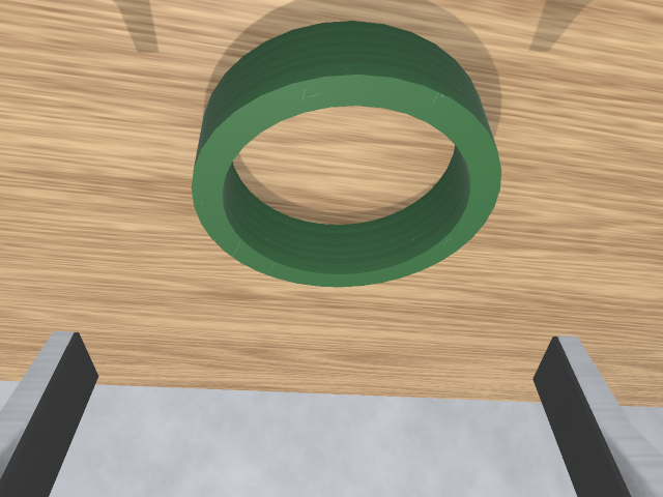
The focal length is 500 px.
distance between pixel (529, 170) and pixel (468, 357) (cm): 16.2
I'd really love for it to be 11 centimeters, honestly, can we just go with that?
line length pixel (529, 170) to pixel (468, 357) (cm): 16.2
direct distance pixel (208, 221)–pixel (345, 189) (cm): 5.3
